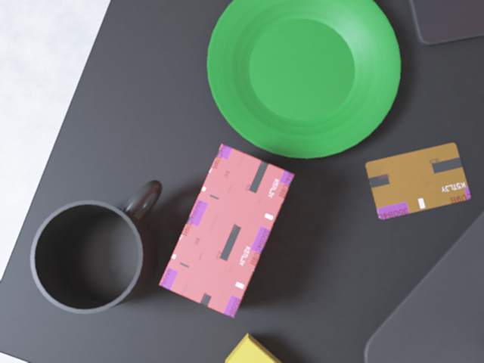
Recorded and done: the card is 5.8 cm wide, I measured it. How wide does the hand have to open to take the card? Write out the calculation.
Real size = 5.8 cm (given)
No estimate is needed, so the answer is 5.8 cm.
